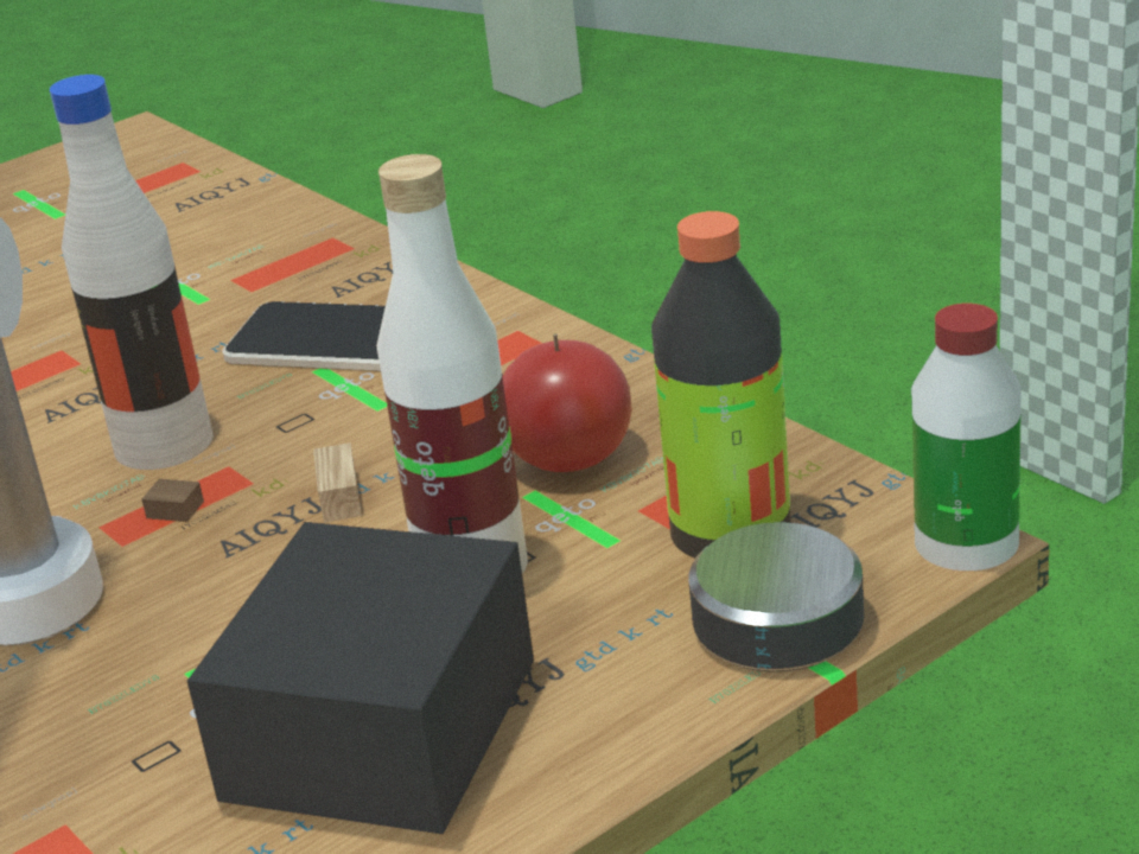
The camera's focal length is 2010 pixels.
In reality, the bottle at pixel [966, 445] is 5 centimeters wide.
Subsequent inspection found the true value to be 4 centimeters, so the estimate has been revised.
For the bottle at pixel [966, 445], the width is 4 centimeters.
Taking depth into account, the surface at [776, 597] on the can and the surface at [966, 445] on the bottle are 9 centimeters apart.
